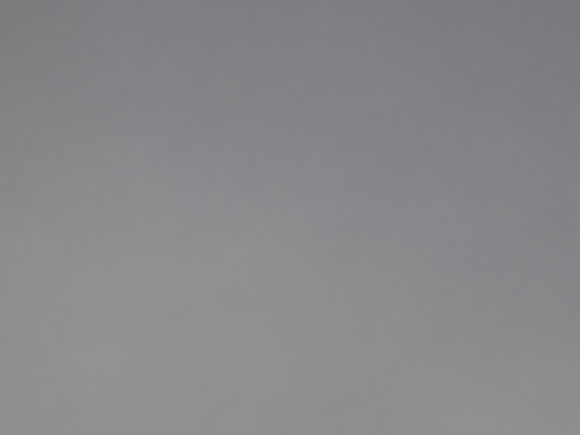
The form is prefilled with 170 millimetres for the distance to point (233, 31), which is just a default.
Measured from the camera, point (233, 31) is 482 millimetres away.
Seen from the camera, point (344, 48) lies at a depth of 482 millimetres.
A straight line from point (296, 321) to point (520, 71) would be 41 millimetres long.
